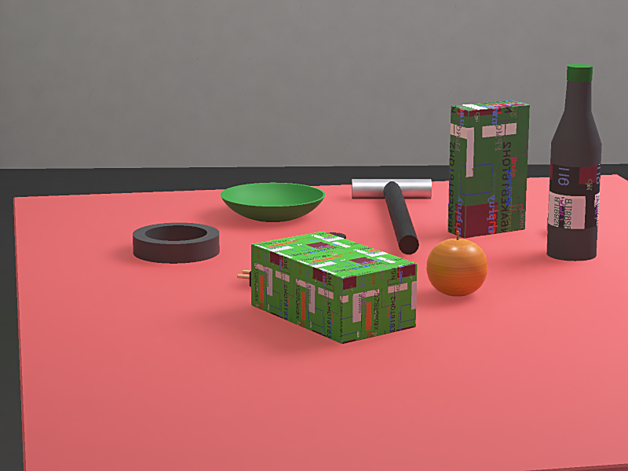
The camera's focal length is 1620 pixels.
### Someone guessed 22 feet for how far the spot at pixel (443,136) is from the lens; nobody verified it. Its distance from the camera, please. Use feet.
17.9

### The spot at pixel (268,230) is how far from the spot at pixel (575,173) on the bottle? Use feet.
1.3

